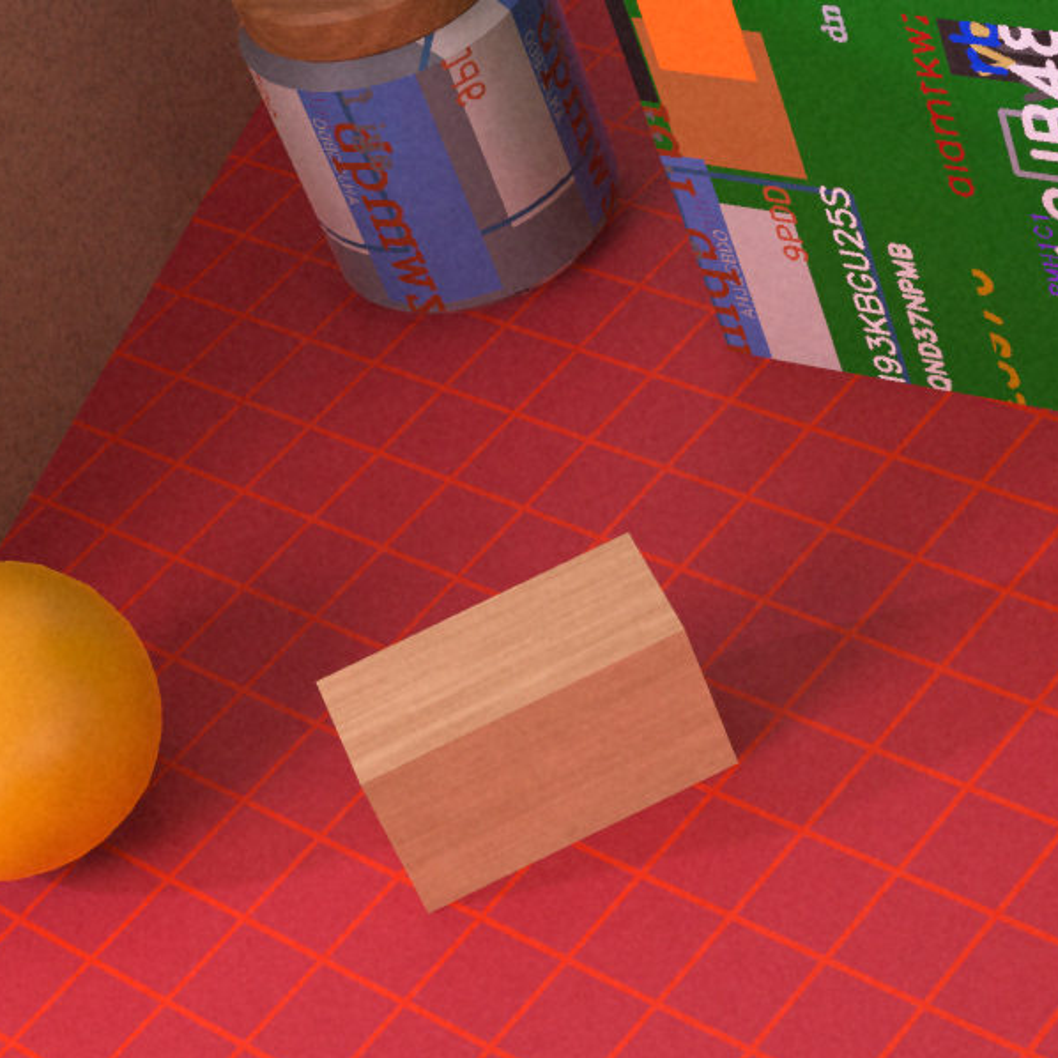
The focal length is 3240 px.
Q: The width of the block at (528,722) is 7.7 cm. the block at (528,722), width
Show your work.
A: Physical size = 7.7 cm (given)
There's nothing to calculate: the width is 7.7 cm.
